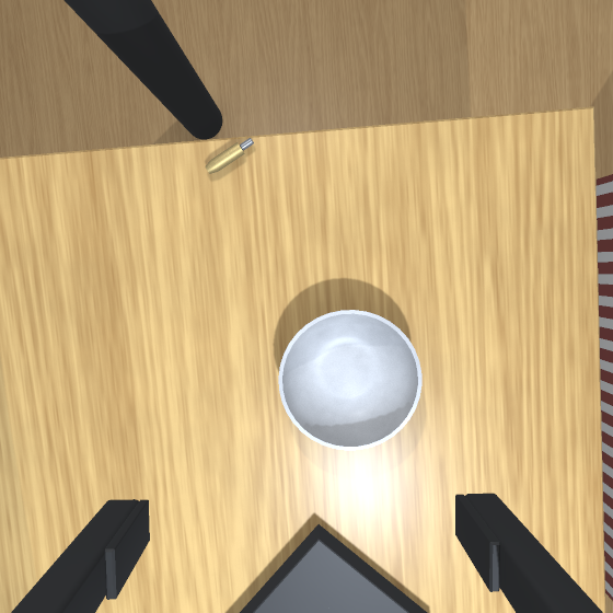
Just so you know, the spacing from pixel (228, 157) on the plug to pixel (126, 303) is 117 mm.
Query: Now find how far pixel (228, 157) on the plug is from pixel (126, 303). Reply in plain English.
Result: Based on your figure, 117 mm.
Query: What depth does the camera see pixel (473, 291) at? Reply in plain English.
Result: The camera is 301 mm from pixel (473, 291).
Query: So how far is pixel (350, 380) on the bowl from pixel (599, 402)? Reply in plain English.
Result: I get 165 mm.
